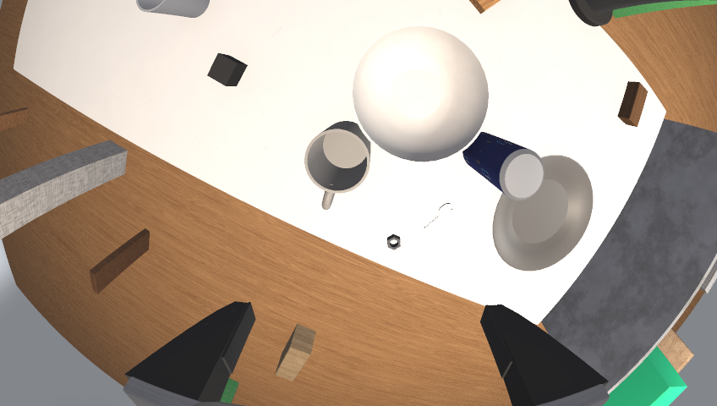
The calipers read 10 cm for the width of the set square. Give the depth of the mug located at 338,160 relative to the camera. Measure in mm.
384 mm.
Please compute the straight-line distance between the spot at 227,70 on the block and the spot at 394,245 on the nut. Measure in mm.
341 mm.
